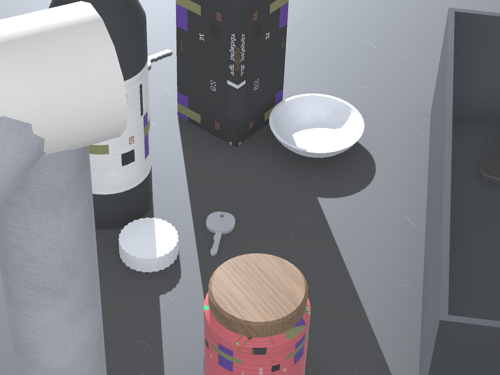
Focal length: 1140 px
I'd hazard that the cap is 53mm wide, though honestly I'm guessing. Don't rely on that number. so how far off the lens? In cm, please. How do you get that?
Actual size ≈ 4.8 cm
Endpoints: (118, 246), (178, 243)
Size in pixels = sqrt((178 - 118)^2 + (246 - 243)^2) = 60 px
Depth = focal length * actual size / size in pixels = 1140 * 4.8 / 60 = 91.2 cm
